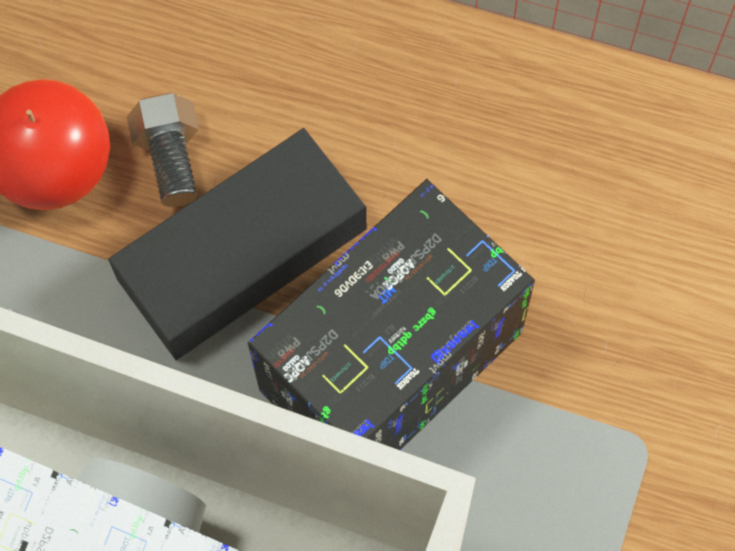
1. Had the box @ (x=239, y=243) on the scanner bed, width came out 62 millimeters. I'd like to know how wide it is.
62 millimeters
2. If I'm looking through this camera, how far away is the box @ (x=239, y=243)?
902 millimeters
